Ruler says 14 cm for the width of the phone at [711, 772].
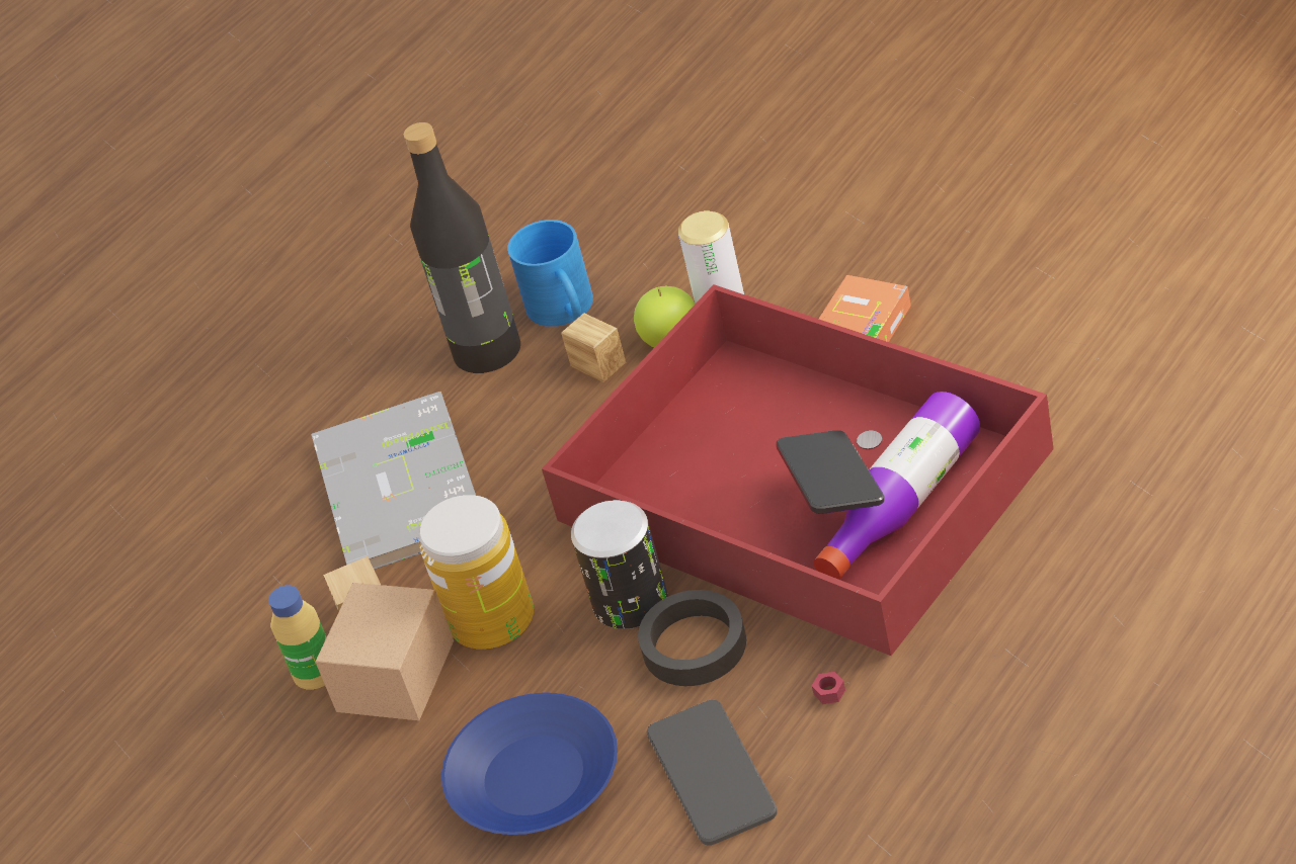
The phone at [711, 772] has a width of 14 cm.
